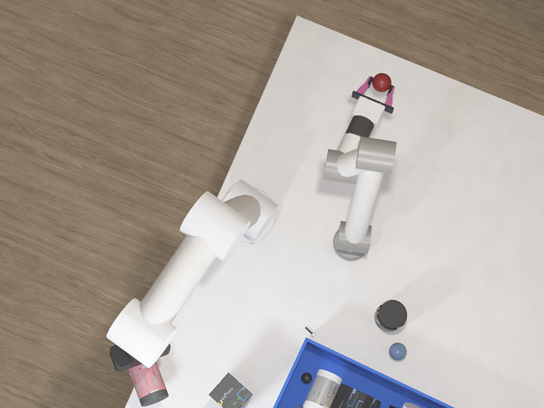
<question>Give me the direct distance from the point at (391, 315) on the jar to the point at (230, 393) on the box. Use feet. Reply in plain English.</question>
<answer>1.4 feet</answer>
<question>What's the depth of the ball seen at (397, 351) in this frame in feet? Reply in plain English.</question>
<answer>Roughly 9.3 feet.</answer>
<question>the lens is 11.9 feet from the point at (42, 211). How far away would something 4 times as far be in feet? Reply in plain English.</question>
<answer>That would be 47.6 feet.</answer>
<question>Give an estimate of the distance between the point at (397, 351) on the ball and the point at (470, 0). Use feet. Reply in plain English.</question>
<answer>I get 4.7 feet.</answer>
